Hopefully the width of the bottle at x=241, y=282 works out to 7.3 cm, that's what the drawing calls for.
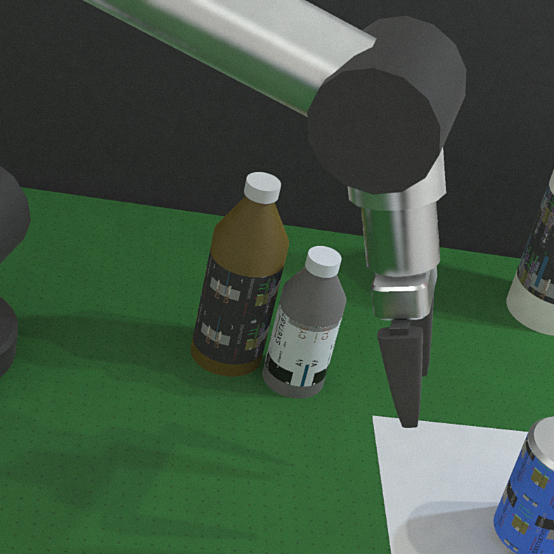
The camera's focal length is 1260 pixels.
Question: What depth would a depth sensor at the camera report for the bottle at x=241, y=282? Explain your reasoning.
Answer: Physical span ~ 6.6 cm
Endpoints: (207, 266), (280, 281)
Span in the image = sqrt((280 - 207)**2 + (281 - 266)**2) = 75 px
Distance from the camera = focal length * physical span / span in the image = 1260 * 6.6 / 75 = 110.9 cm
